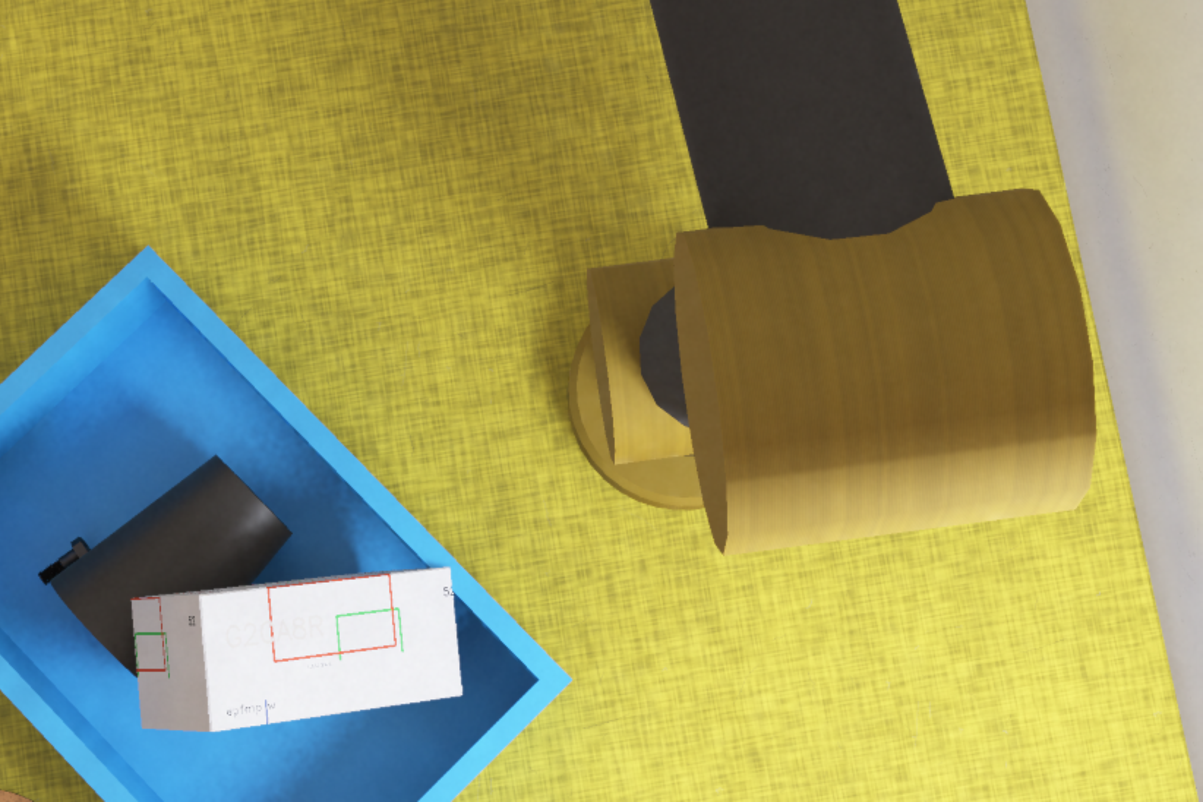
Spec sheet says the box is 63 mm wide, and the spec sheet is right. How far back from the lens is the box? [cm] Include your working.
Physical span = 6.3 cm (from the question)
Edge pixels: (288, 582), (303, 717)
Apparent span = sqrt((303 - 288)^2 + (717 - 582)^2) = 136 px
Focal length ≈ 2410 px
Depth = focal length * physical span / apparent span = 2410 * 6.3 / 136 = 111.6 cm
